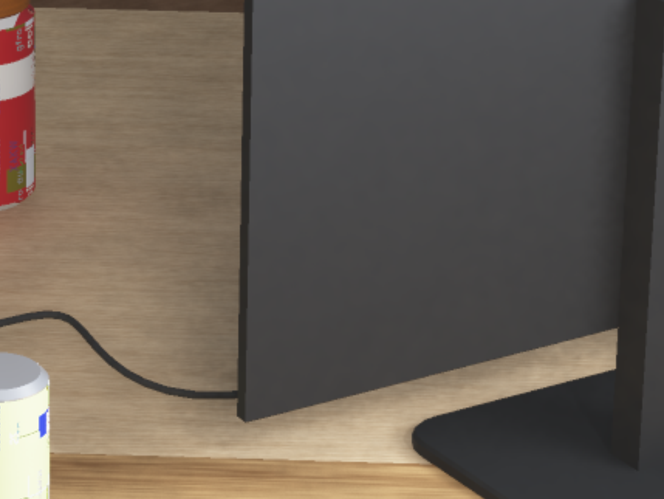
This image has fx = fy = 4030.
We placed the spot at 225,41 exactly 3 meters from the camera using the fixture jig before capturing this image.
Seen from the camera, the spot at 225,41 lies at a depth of 3 meters.
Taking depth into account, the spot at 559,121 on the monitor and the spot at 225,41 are 0.8 meters apart.
